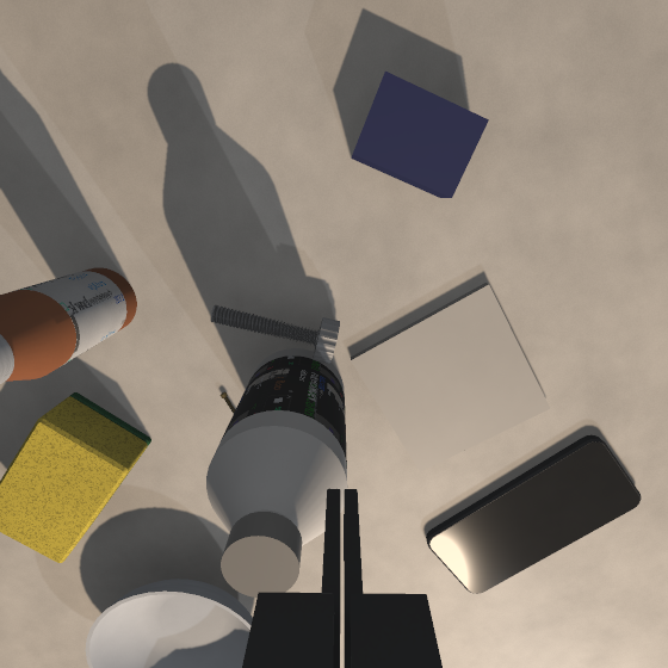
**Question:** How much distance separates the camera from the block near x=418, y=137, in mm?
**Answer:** Approx. 232 millimetres.

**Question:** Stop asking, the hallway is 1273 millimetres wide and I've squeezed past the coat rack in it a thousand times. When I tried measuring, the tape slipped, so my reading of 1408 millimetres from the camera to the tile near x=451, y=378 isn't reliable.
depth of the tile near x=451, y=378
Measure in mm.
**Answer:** Approx. 299 millimetres.

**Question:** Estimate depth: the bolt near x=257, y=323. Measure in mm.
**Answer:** Approx. 277 millimetres.

